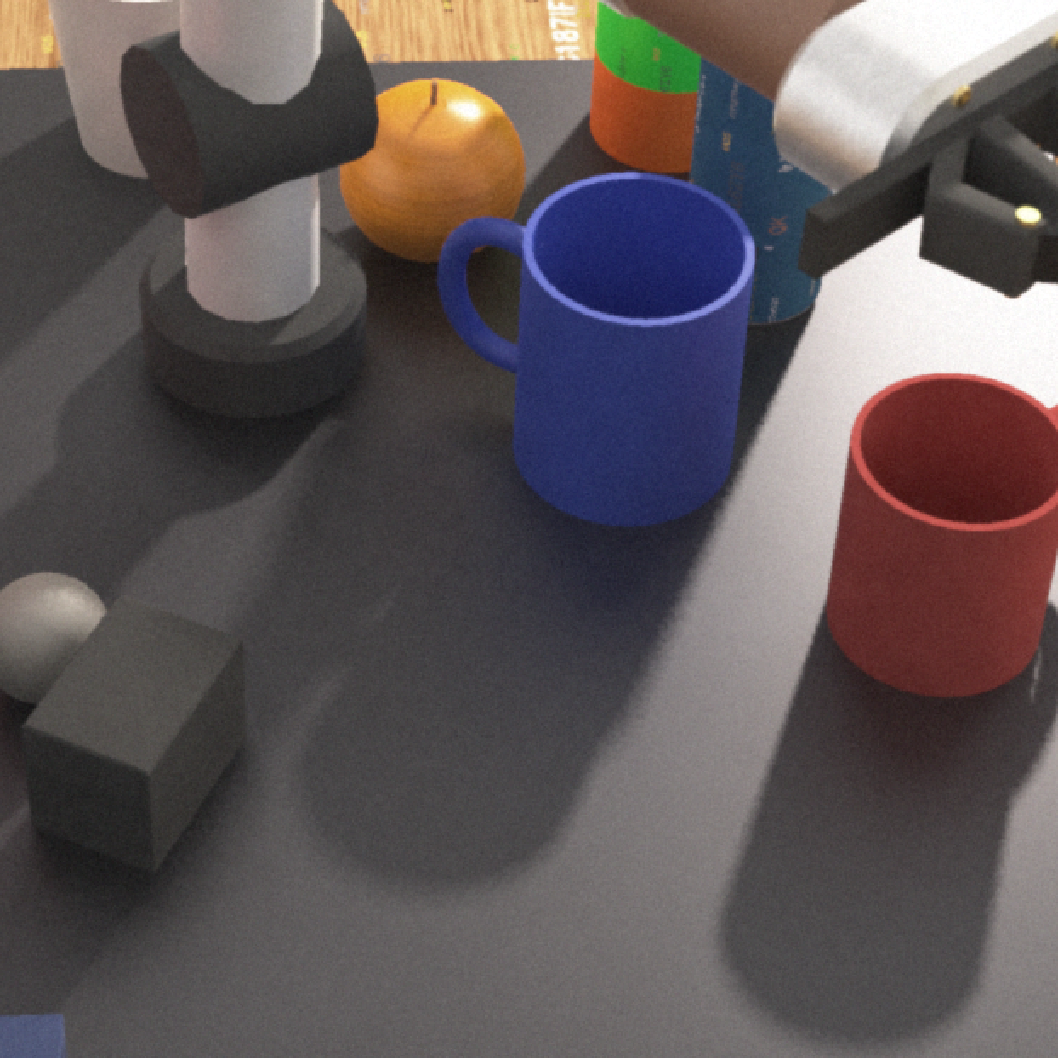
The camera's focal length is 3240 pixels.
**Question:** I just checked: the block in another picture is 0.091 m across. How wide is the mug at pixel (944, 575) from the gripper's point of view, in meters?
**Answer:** 0.07

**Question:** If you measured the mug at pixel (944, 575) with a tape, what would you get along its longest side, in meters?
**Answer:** 0.108

